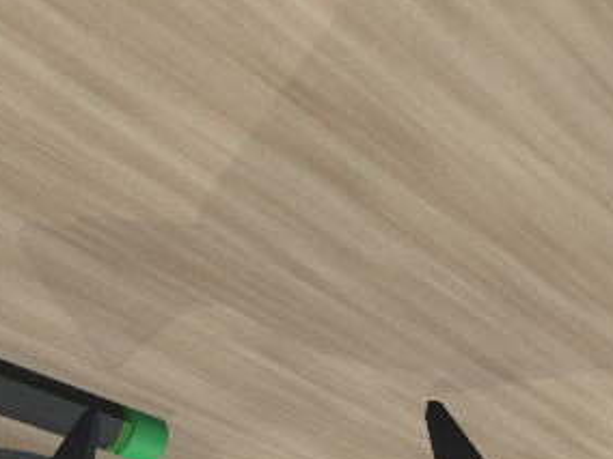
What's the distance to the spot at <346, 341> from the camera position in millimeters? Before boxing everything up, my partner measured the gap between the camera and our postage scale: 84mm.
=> 124
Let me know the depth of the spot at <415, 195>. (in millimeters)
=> 92
